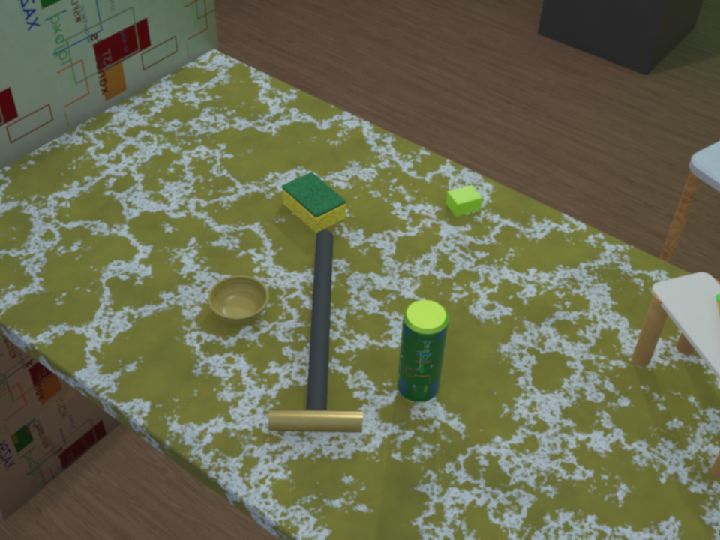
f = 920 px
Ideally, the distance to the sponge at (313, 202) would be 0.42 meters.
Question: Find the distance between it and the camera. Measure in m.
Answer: 1.343

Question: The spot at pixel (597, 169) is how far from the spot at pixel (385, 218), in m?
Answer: 1.51

